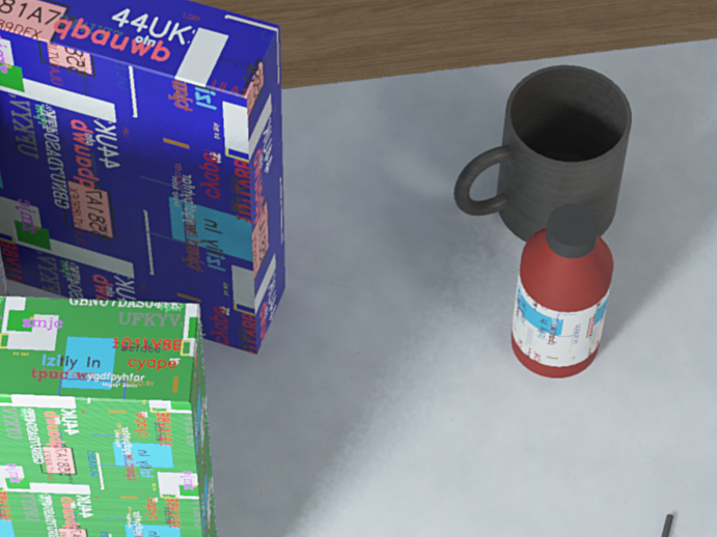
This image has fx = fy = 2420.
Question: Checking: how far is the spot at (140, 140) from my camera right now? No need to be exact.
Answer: 53 inches

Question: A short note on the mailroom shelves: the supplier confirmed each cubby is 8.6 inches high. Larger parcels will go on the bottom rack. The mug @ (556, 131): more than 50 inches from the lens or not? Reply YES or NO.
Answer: YES

